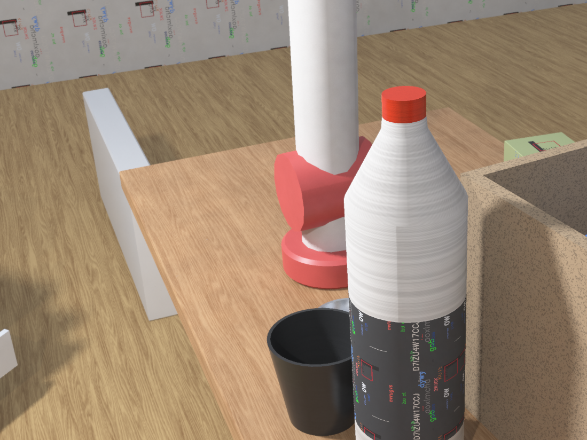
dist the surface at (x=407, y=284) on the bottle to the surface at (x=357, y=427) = 16 cm
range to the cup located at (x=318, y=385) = 77 cm
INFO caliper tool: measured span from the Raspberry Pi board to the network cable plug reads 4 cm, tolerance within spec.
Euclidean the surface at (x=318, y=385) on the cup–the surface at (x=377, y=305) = 13 cm
